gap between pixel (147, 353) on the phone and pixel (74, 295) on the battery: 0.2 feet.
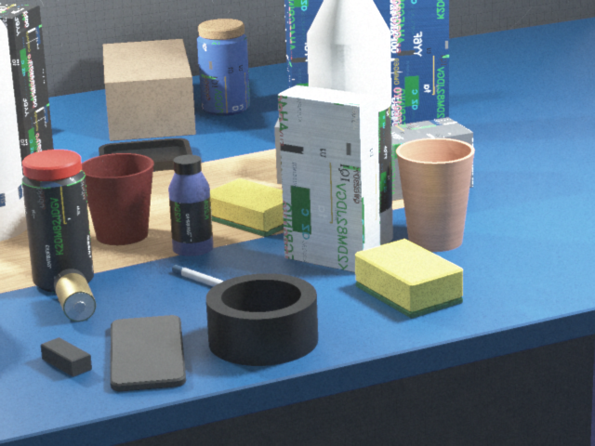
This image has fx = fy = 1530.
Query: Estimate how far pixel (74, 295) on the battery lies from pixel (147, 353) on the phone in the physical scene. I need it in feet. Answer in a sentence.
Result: I get 0.2 feet.
